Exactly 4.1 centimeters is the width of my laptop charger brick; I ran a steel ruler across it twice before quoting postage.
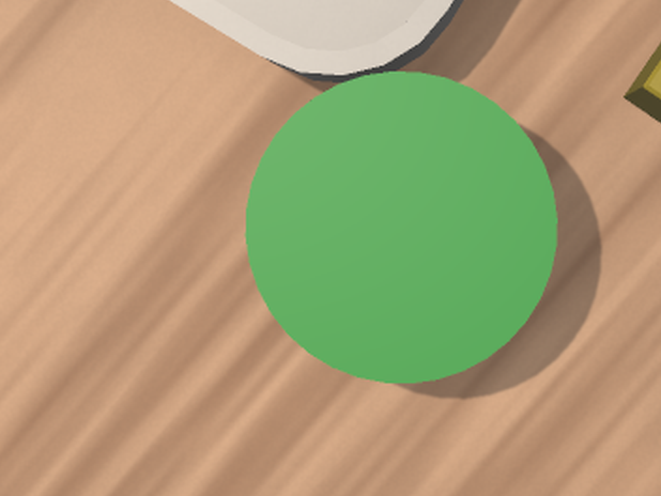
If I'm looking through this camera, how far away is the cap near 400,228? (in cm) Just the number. 23.5
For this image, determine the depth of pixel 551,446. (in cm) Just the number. 25.8
